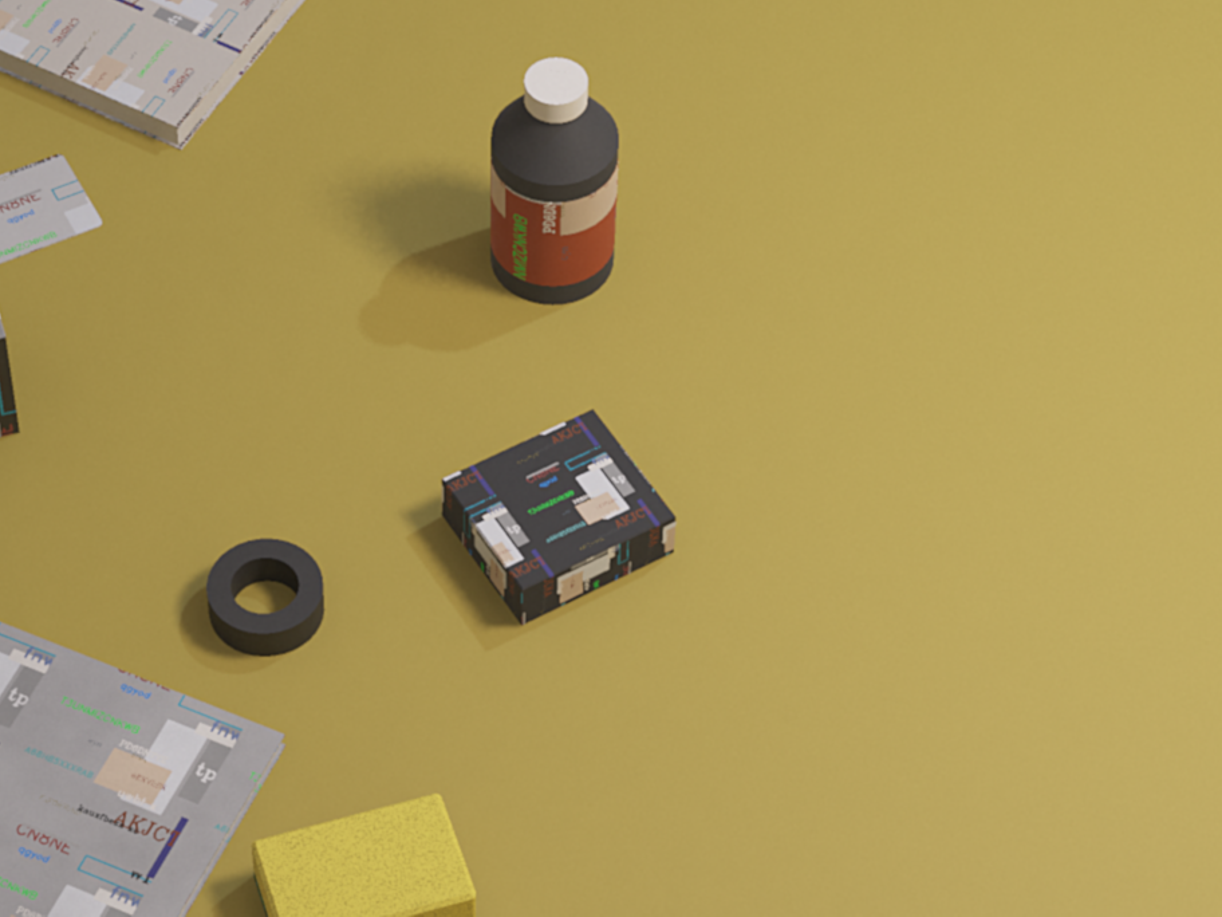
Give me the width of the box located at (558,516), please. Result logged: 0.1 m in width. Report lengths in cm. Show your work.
Physical size = 10.0 cm (as stated)
No estimate is needed, so the answer is 10.0 cm.
